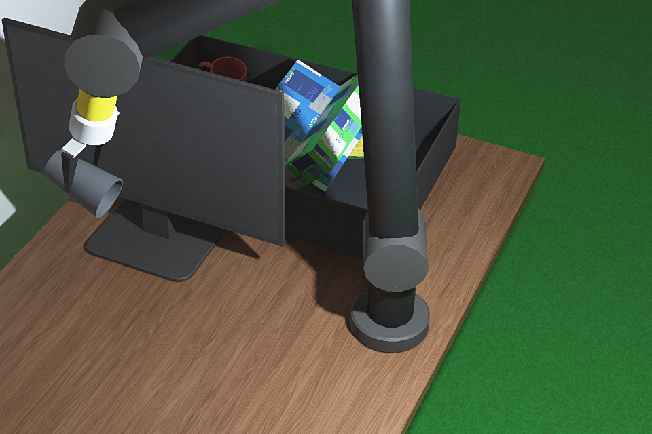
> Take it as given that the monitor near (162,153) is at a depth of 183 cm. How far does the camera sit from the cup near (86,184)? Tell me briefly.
The camera is 164 cm from the cup near (86,184).
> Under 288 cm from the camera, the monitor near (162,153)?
yes
